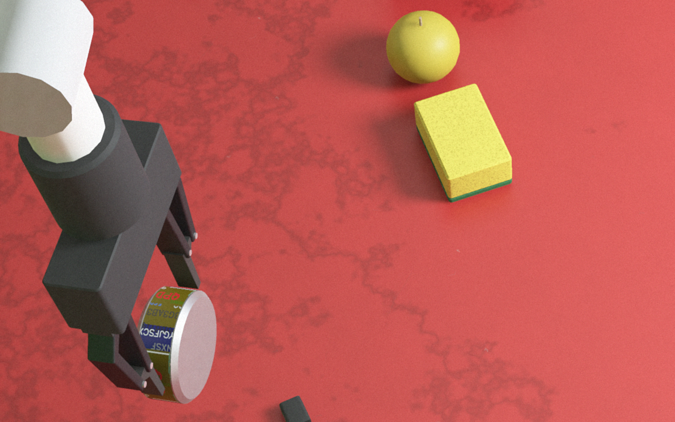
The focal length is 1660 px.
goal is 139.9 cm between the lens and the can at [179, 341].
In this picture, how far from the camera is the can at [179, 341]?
Roughly 120 cm from the viewpoint.

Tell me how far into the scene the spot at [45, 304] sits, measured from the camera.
Close to 144.7 cm.

